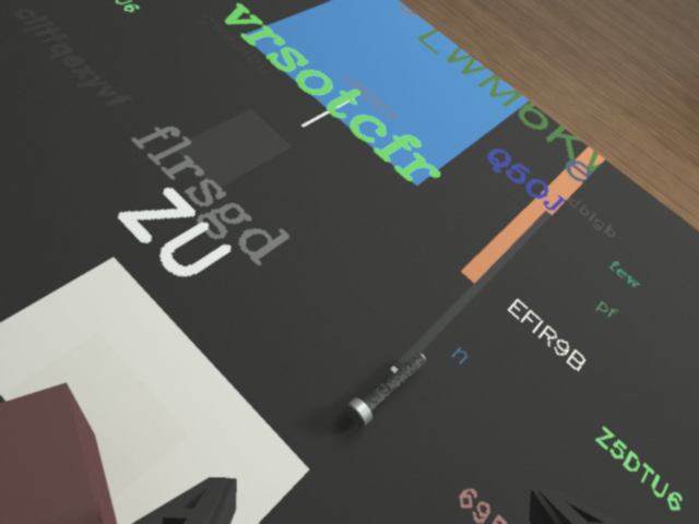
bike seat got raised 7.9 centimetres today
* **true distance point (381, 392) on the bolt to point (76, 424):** 10.1 centimetres
